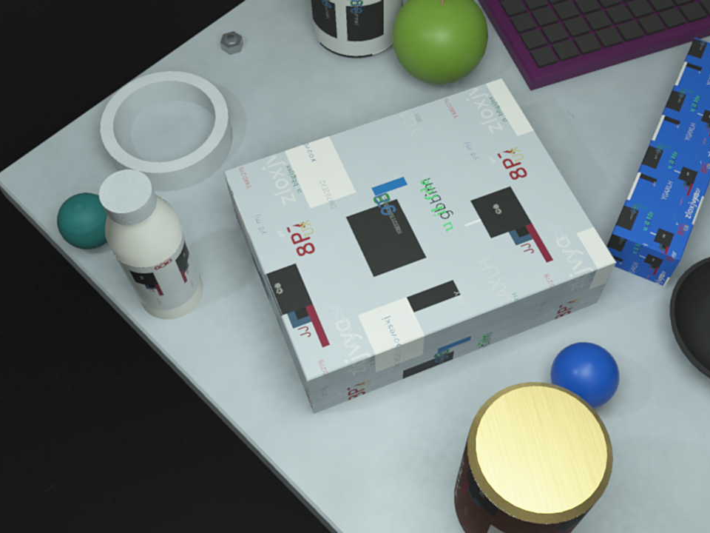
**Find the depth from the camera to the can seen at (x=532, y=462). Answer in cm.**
About 44.6 cm.

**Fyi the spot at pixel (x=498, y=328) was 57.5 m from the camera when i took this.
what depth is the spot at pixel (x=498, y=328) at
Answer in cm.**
I think there's been a mix-up: it looks like 57.5 cm, not 57.5 m.

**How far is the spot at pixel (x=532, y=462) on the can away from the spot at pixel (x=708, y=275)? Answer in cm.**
About 23.1 cm.

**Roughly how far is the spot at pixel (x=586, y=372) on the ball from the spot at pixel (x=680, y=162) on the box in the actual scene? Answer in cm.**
About 17.8 cm.

